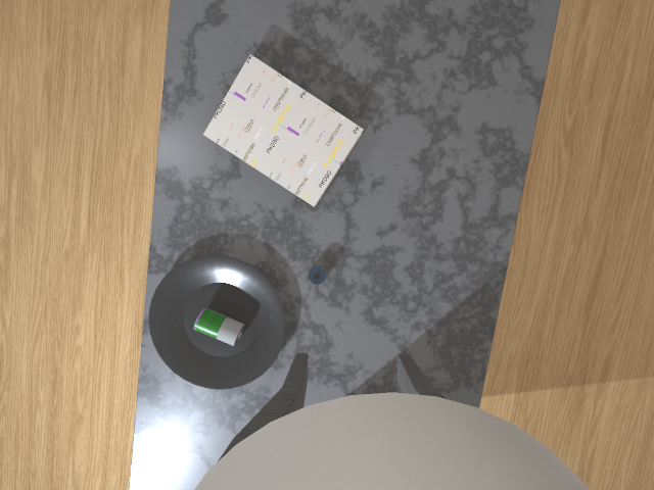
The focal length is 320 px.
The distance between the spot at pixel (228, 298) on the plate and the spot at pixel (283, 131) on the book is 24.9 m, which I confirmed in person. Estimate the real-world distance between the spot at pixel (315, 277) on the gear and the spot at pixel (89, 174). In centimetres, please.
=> roughly 108.2 cm
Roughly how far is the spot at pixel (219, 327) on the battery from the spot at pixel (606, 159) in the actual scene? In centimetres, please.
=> roughly 128.8 cm
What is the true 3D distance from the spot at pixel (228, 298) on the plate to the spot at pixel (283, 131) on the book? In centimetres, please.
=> It looks closer to 24.9 cm, so I'd double-check that 24.9 m.
